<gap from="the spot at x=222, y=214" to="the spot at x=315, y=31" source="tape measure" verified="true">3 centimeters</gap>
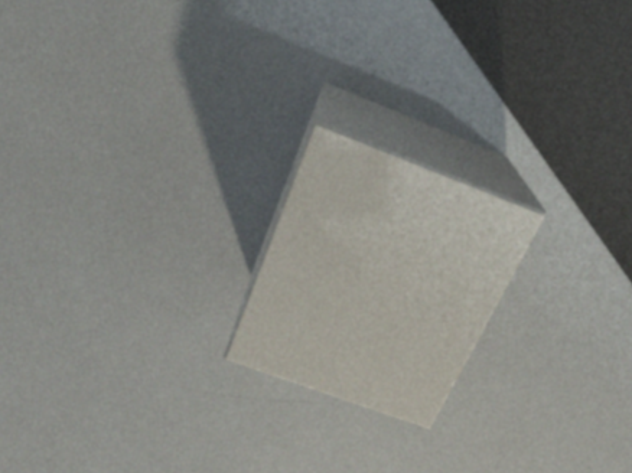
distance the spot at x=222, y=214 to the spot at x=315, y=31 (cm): 3
